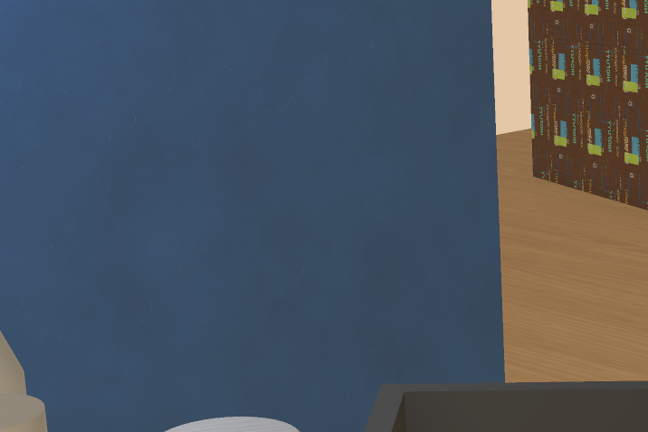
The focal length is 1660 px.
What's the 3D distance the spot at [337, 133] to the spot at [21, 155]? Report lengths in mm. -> 238 millimeters.
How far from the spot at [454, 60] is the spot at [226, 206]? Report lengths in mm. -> 215 millimeters.
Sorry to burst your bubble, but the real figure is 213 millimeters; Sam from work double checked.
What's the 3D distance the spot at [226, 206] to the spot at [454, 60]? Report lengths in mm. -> 213 millimeters.
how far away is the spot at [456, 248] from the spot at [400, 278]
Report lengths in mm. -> 55 millimeters.
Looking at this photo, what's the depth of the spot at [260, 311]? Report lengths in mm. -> 1108 millimeters.
